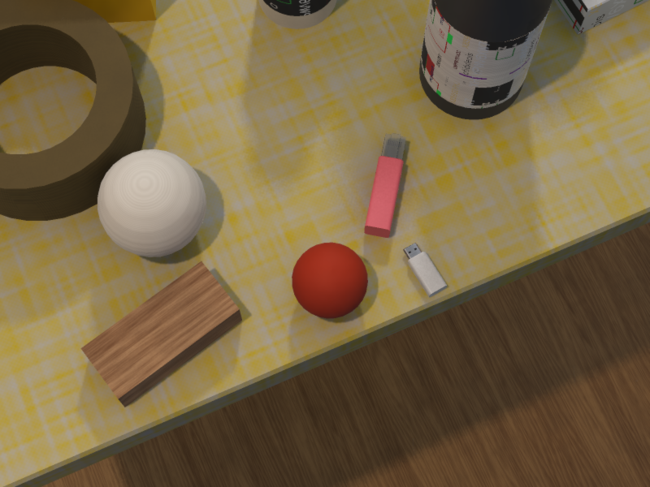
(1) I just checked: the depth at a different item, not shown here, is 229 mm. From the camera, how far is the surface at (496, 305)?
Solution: 1282 mm, roughly.
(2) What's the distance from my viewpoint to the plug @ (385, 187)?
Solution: Approximately 641 mm.
